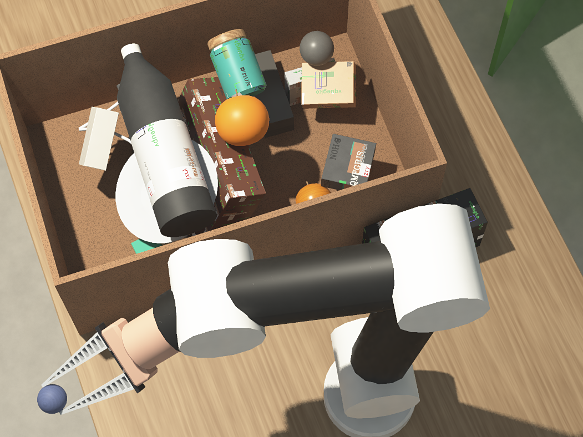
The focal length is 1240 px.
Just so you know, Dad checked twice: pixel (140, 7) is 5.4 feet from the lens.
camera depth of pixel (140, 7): 5.4 feet
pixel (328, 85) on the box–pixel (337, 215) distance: 0.7 feet
